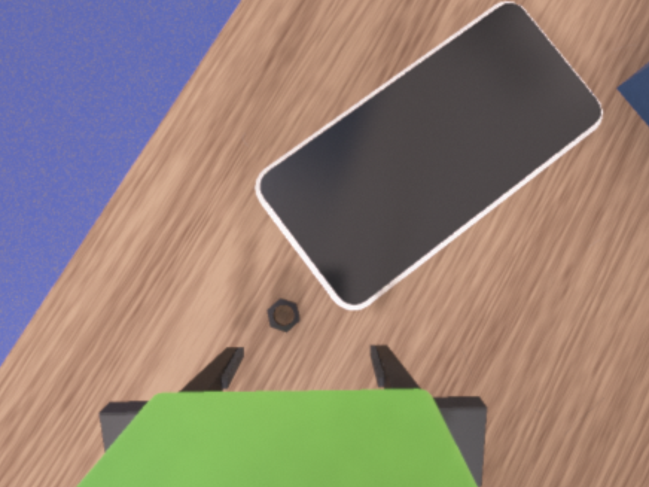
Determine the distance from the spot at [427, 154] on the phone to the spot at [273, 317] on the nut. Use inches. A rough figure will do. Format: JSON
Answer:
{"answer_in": 4}
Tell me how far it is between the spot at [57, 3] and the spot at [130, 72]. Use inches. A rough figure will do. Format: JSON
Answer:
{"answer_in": 13}
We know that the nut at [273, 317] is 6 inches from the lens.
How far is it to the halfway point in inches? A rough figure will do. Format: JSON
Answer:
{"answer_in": 3}
